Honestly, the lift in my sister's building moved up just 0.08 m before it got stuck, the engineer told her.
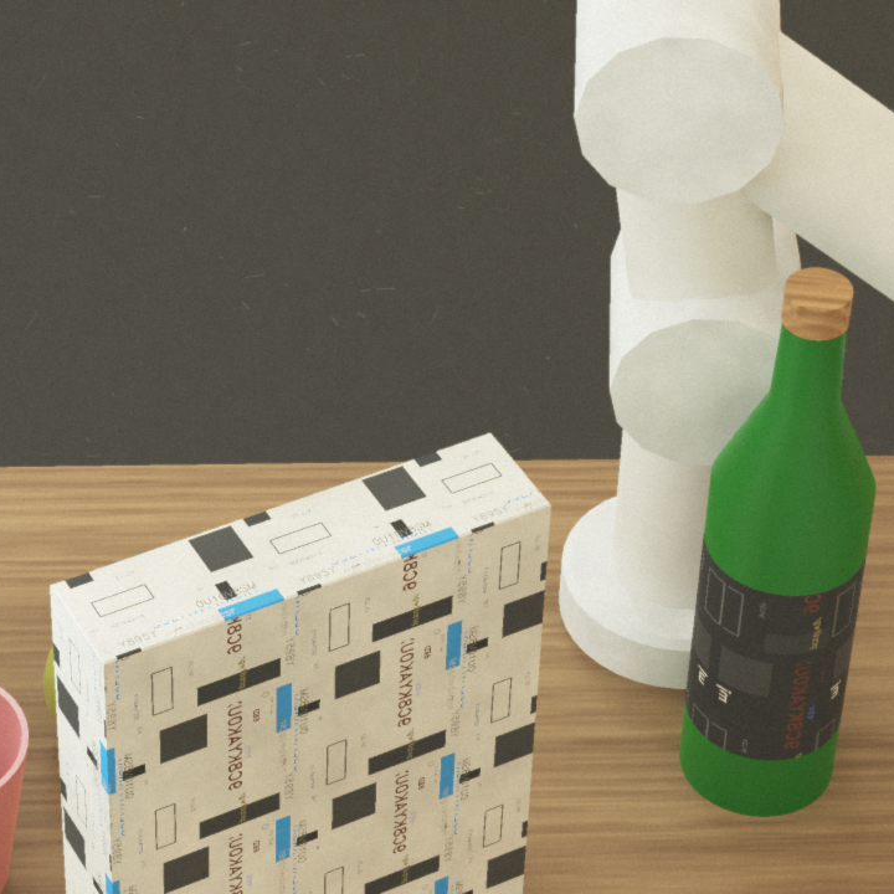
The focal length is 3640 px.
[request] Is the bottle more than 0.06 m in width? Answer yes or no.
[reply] yes
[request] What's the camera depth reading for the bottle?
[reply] 1.66 m
